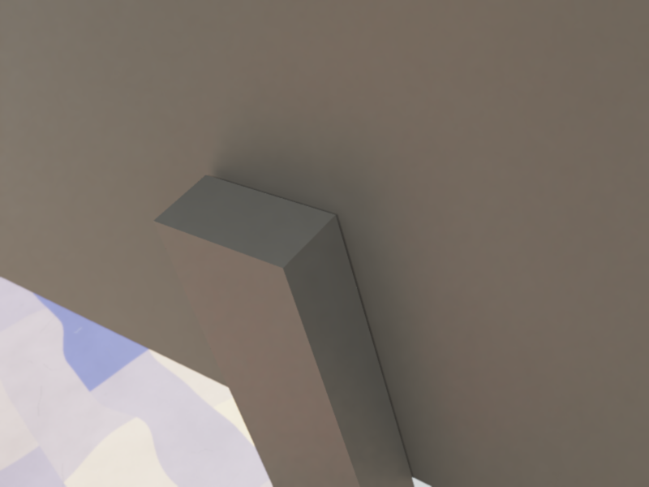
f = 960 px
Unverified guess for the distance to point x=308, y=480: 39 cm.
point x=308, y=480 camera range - 36.1 cm.
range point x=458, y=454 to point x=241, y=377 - 8 cm.
